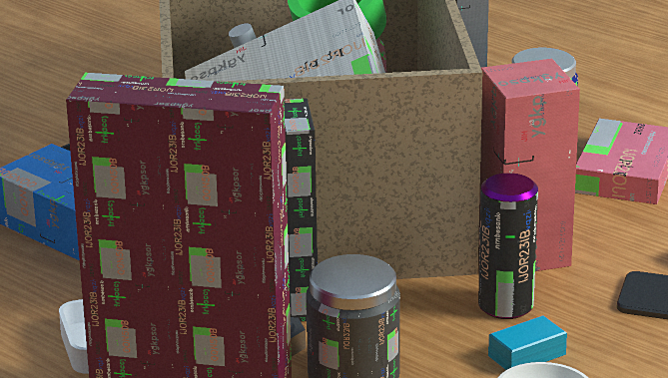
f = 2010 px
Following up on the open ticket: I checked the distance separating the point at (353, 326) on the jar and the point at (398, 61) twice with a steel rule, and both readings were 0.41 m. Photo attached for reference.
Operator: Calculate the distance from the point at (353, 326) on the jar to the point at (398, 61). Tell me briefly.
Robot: I get 0.41 m.
